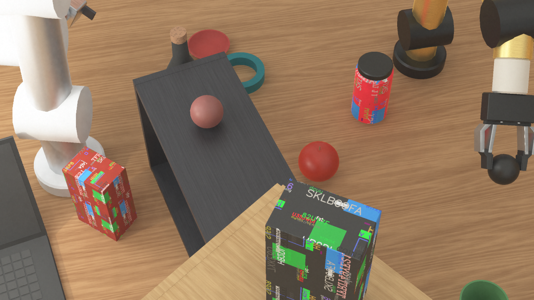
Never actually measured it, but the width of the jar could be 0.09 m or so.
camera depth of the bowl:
1.89 m
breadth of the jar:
0.07 m
